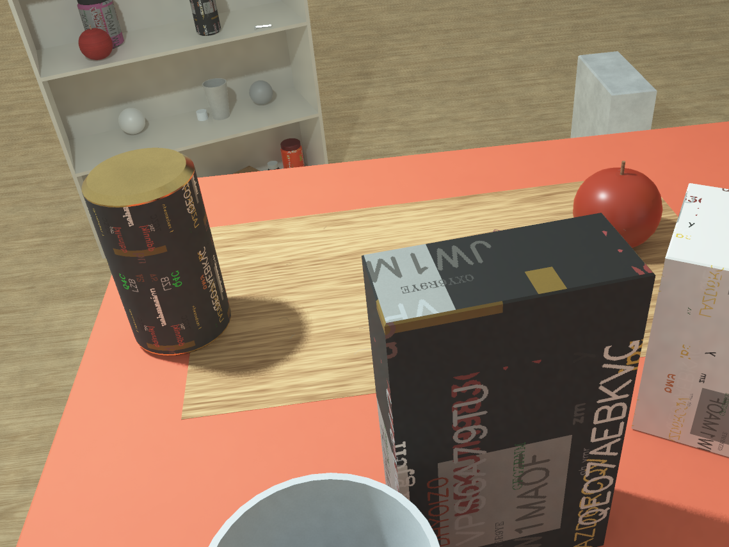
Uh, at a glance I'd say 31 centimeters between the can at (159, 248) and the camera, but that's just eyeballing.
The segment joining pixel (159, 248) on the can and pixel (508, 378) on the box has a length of 24.3 centimeters.
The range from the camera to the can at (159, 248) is 42.9 centimeters.
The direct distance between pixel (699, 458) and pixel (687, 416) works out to 2.5 centimeters.
